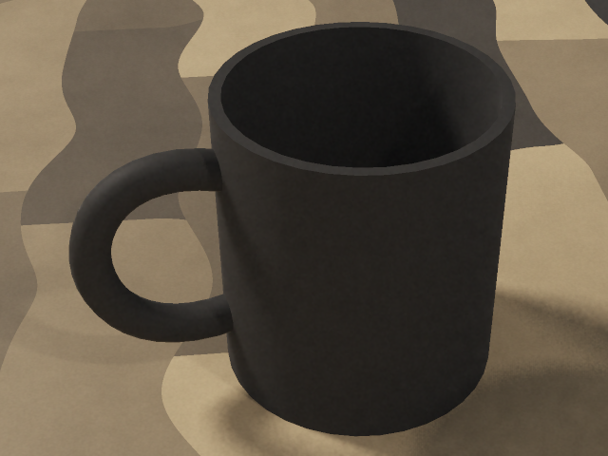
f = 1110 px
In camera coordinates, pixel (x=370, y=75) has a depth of 29.5 cm.
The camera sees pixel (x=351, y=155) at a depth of 31 cm.
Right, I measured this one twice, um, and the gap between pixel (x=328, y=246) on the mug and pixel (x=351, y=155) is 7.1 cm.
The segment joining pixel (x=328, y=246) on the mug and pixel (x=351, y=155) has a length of 7.1 cm.
